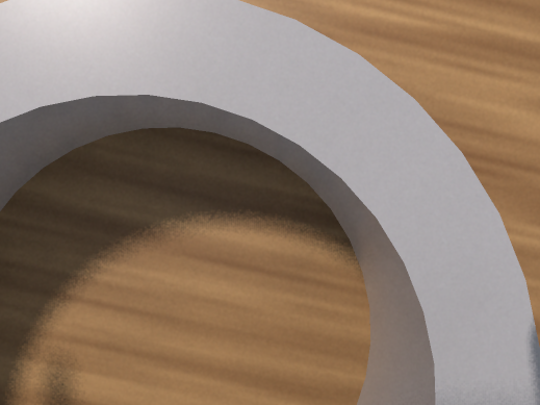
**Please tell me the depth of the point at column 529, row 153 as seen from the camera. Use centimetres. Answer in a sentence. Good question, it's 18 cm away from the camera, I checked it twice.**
The stated value is 18 cm.

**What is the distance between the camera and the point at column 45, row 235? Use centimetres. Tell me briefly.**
Depth: 17.6 cm.

